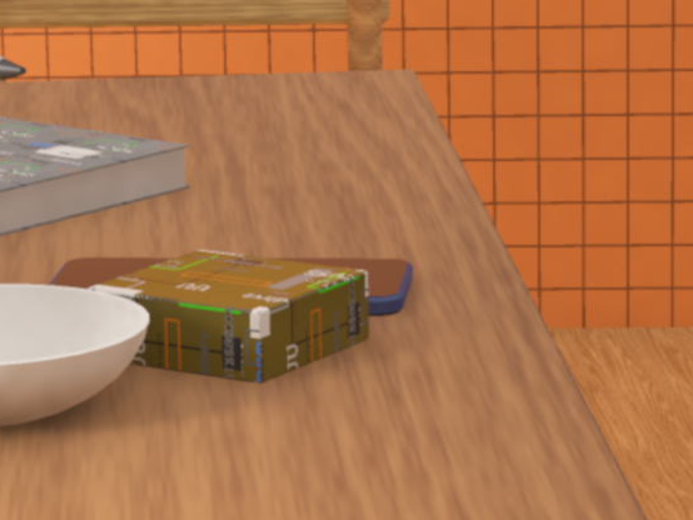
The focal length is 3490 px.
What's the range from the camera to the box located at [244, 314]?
approx. 1.33 metres
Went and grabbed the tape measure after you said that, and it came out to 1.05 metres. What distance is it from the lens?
1.05 metres
